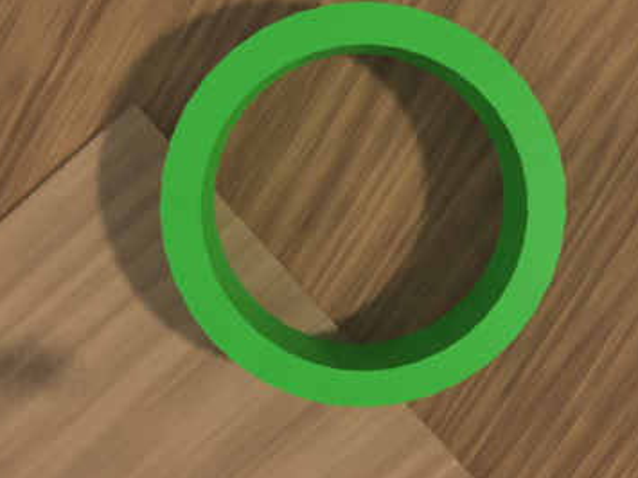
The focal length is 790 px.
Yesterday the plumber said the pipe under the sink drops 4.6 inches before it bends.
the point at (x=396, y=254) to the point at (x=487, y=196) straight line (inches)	1.1
